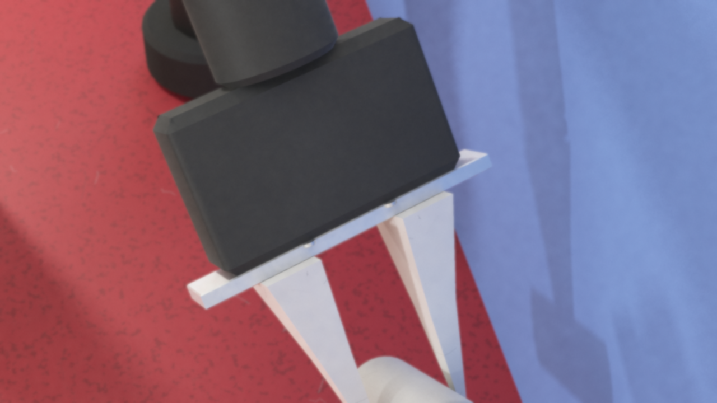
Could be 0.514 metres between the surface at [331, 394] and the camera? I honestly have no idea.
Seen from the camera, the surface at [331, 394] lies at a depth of 0.614 metres.
